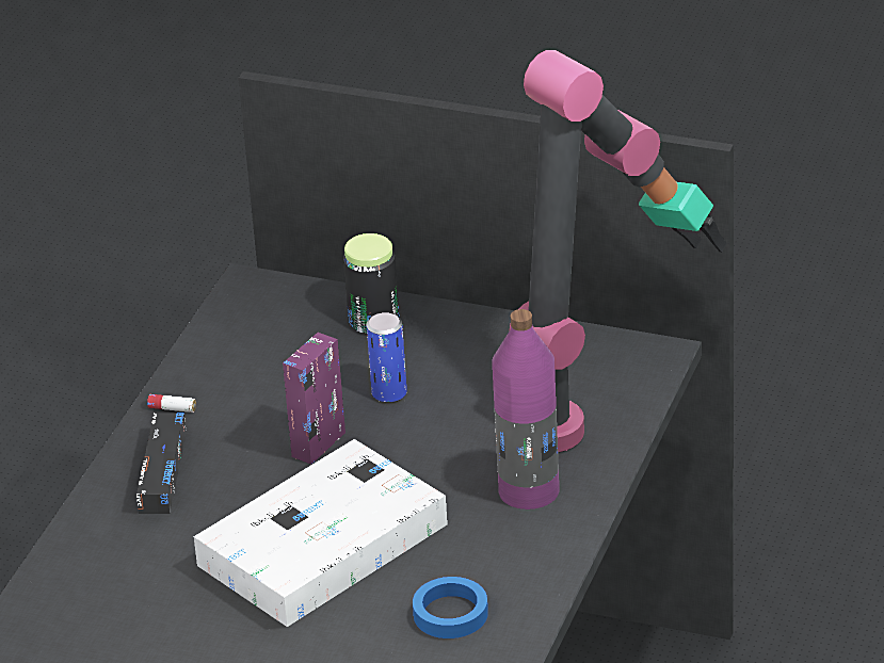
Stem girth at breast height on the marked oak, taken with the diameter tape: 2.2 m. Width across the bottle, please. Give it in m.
~0.09 m
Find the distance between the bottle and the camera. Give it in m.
~4.85 m
